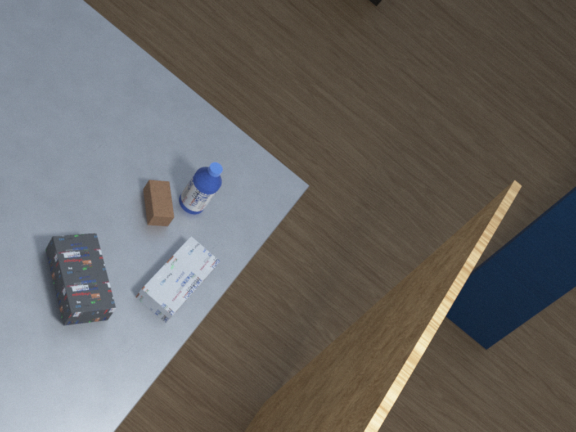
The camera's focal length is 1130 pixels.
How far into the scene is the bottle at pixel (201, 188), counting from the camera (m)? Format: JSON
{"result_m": 2.49}
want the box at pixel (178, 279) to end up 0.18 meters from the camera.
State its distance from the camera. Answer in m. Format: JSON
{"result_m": 2.42}
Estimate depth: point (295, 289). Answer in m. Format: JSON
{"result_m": 3.75}
